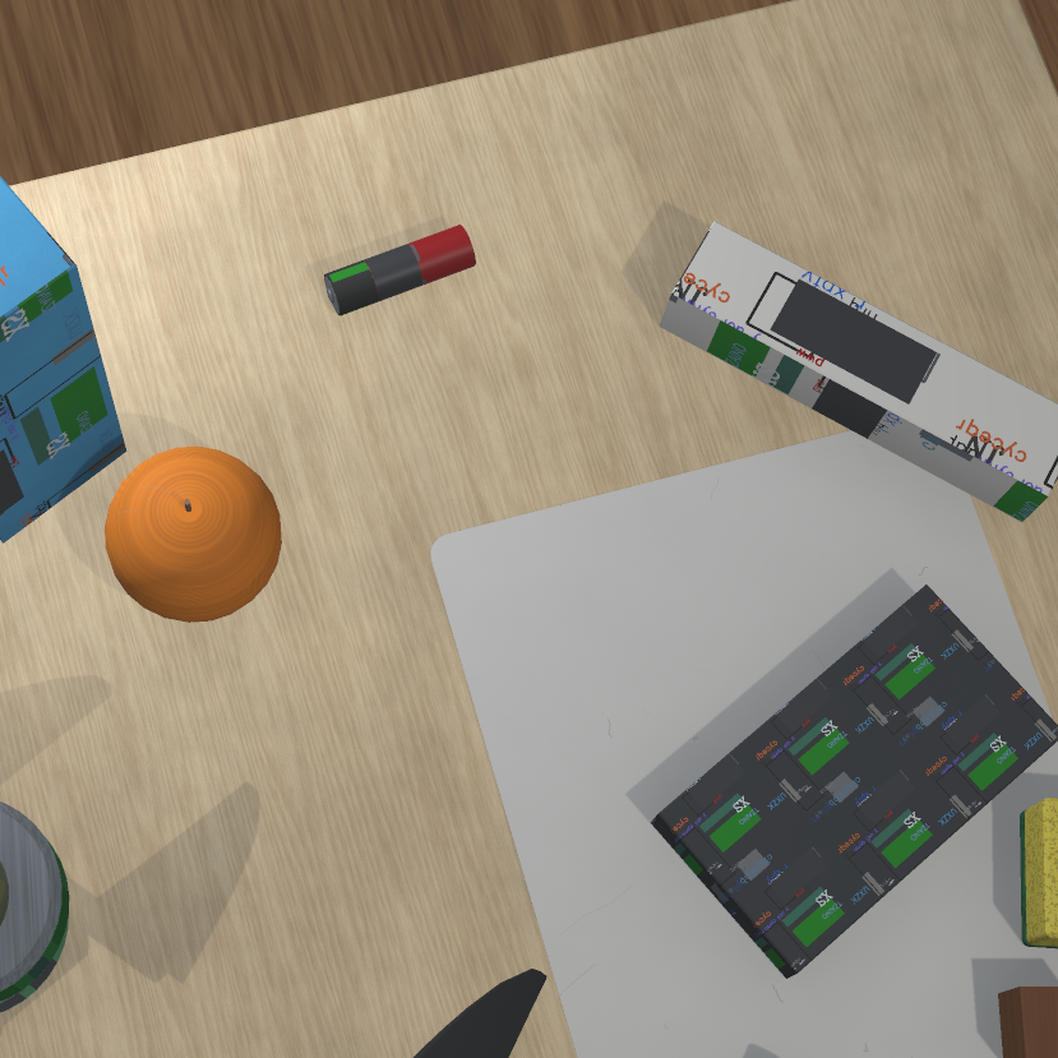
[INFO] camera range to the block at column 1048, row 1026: 36 in
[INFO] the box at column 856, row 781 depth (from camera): 37 in
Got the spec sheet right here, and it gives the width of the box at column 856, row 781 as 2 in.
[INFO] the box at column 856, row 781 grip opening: 2 in
